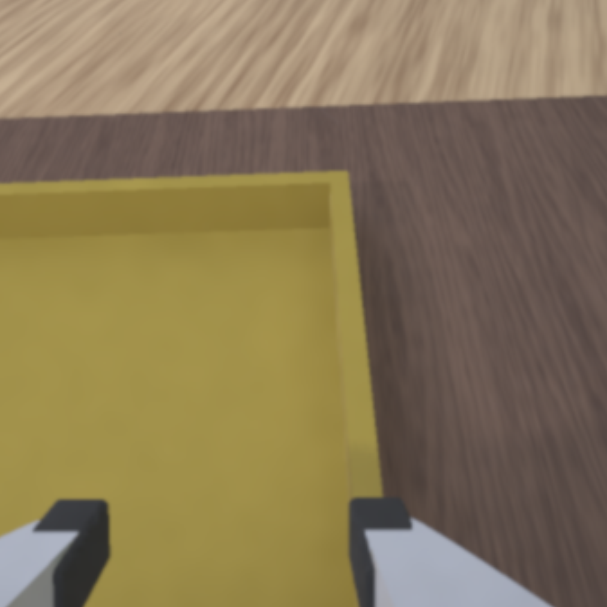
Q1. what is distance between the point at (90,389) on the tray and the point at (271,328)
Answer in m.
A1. 0.064 m or so.

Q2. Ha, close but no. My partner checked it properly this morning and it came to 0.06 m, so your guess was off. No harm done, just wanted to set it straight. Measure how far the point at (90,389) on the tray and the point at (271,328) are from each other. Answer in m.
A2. Using the given value, 0.06 m.

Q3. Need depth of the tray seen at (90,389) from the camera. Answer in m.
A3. The camera is 0.196 m from the tray seen at (90,389).

